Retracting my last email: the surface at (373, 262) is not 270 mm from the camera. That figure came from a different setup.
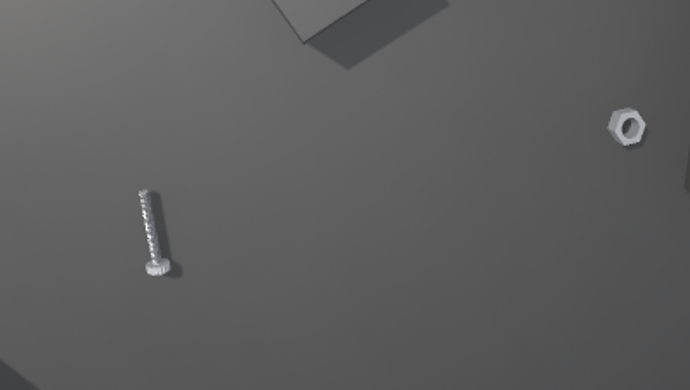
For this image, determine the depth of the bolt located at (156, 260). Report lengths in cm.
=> About 21.9 cm.
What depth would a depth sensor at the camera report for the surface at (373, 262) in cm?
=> About 23.1 cm.
